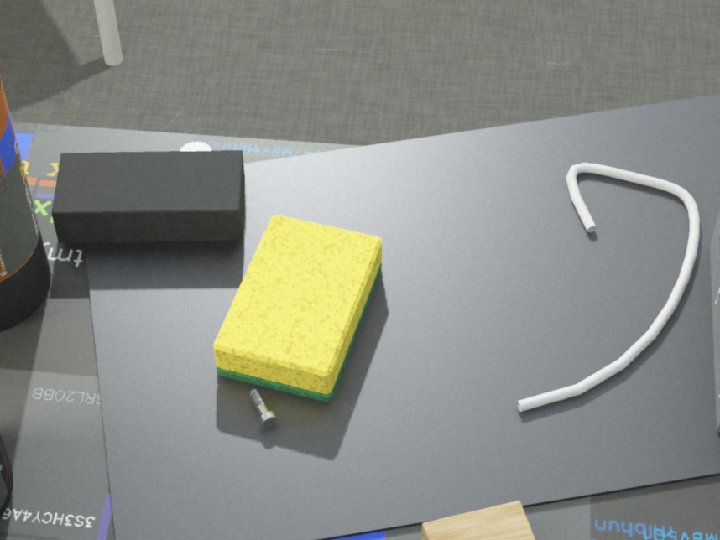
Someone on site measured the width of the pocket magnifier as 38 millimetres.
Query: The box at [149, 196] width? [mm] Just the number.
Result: 54
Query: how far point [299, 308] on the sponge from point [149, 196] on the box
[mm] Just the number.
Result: 121
